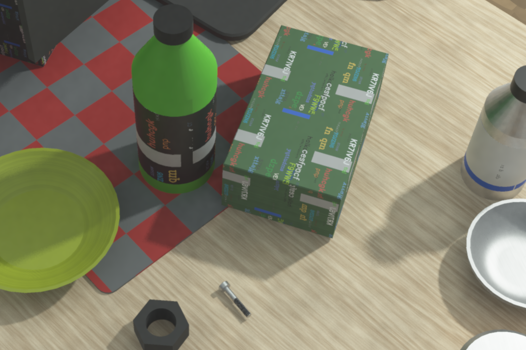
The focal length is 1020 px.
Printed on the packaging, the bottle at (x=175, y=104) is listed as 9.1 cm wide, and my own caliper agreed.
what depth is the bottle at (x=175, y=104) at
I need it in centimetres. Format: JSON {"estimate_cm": 108.2}
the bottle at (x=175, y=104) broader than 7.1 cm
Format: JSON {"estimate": true}
